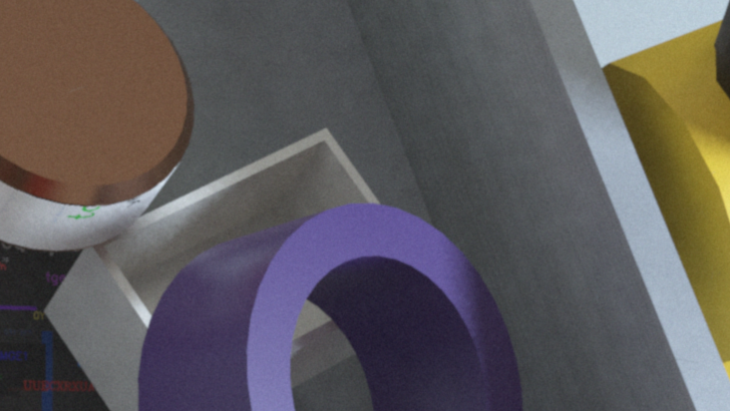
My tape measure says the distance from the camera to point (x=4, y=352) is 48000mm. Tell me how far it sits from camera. It looks closer to 837mm, so I'd double-check that 48000mm.
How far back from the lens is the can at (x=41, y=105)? Around 759mm.
